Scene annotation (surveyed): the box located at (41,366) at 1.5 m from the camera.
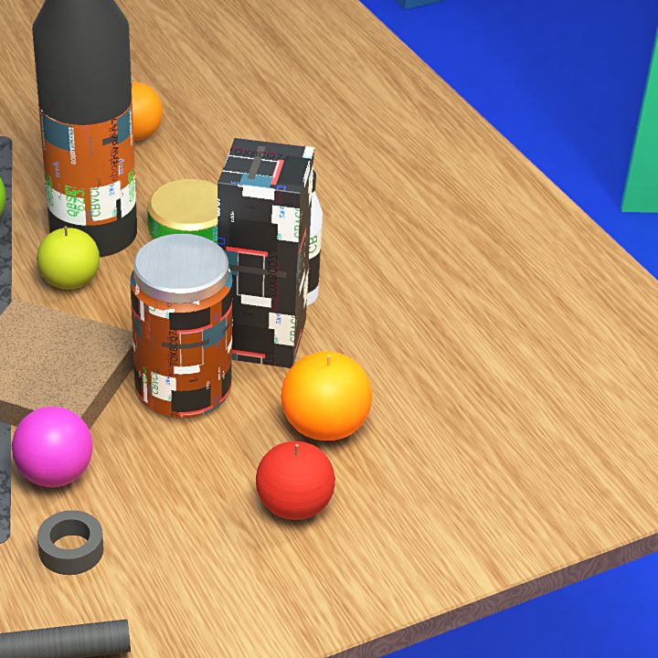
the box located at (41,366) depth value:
1.5 m
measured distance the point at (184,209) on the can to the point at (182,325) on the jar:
0.3 m
